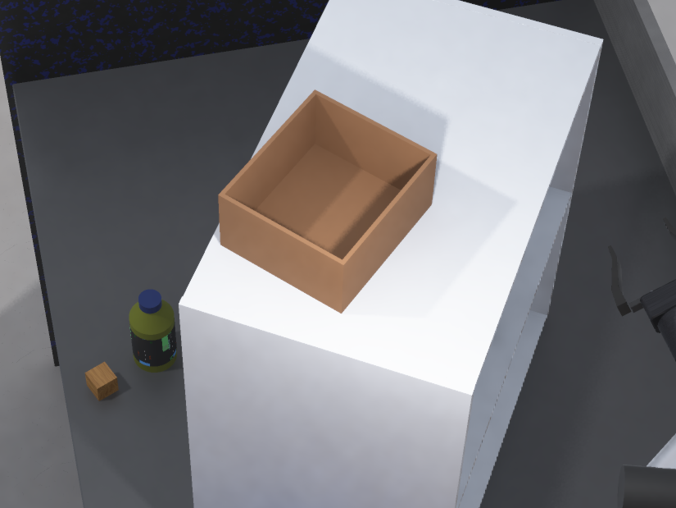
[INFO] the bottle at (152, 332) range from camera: 2.48 m
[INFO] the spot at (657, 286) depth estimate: 2.66 m
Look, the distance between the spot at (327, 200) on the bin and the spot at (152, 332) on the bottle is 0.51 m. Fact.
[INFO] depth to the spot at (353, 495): 2.06 m
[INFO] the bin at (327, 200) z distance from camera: 1.96 m
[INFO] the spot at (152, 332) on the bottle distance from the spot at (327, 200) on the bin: 0.51 m
